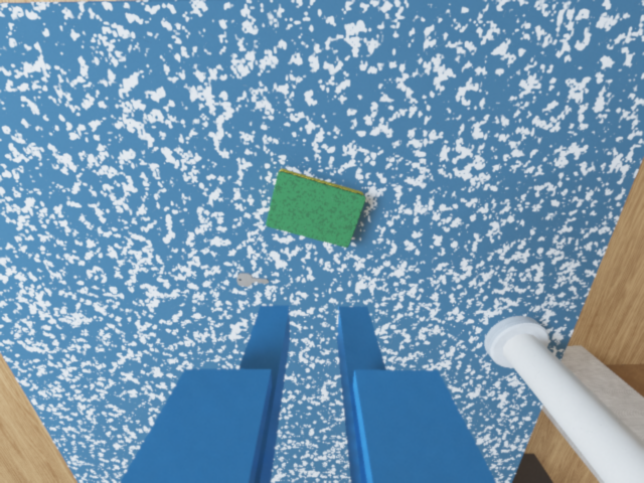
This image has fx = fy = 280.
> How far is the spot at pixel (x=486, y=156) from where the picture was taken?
around 34.5 cm
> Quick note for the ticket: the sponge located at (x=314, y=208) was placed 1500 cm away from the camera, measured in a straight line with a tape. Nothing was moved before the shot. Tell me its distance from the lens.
It looks closer to 34 cm, so I'd double-check that 1500 cm.
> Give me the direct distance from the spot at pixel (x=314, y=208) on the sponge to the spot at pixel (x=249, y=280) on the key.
around 14.8 cm
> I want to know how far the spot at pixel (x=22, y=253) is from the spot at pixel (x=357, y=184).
around 46.4 cm
